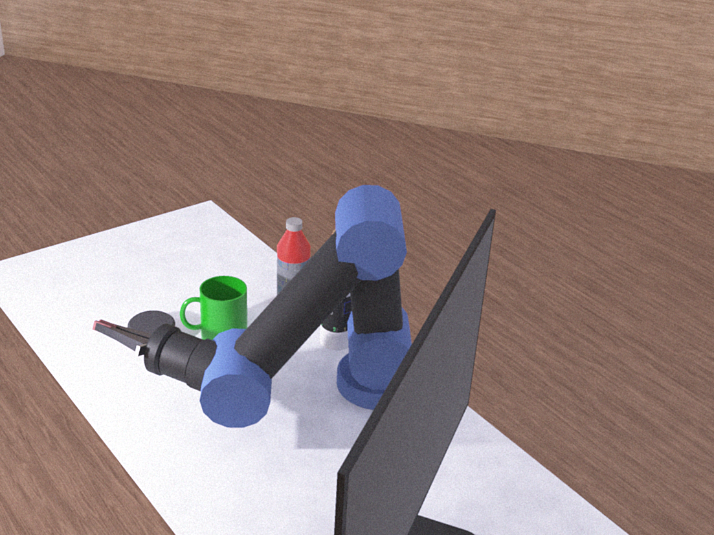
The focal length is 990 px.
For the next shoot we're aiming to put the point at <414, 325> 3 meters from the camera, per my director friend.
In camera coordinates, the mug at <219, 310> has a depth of 1.74 meters.
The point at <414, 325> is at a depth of 3.1 meters.
